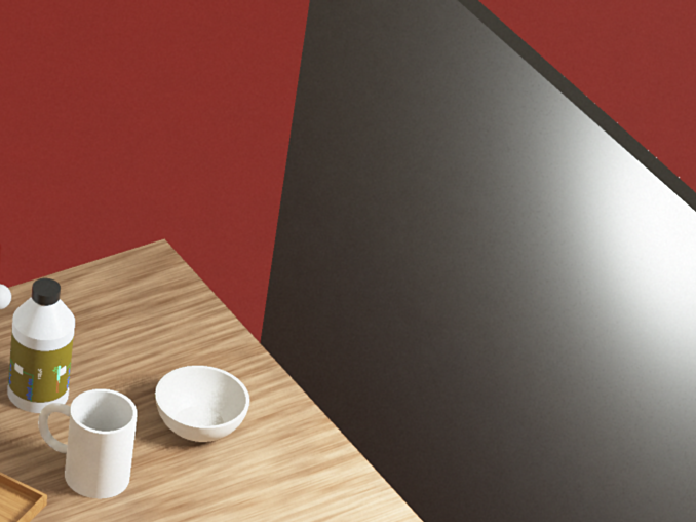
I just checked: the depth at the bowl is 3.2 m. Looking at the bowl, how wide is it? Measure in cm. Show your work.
Depth ≈ 320.0 cm (your figure)
Edge pixels: (156, 403), (248, 403)
Apparent size = 248 − 156 = 92 px
Focal length ≈ 3000 px
Physical size = depth × apparent size ÷ focal length = 320.0 × 92 ÷ 3000 = 9.8 cm
